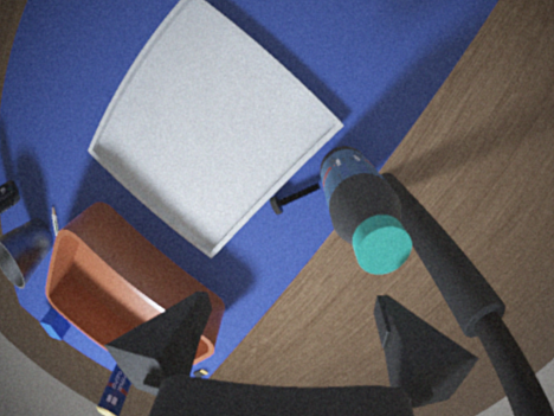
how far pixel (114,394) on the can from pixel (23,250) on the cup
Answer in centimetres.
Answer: I'd say 36.4 centimetres.
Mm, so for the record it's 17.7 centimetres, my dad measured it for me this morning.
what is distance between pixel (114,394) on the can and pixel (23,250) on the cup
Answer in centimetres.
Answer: It comes to 17.7 centimetres.
